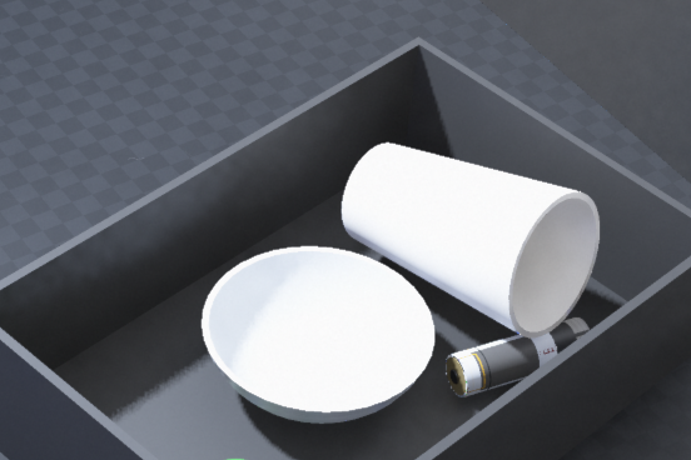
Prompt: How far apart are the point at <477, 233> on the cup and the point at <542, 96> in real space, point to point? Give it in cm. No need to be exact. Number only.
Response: 22

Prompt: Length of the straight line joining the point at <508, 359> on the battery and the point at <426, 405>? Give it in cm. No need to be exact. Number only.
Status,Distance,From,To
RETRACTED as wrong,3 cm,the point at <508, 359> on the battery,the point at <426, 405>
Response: 4

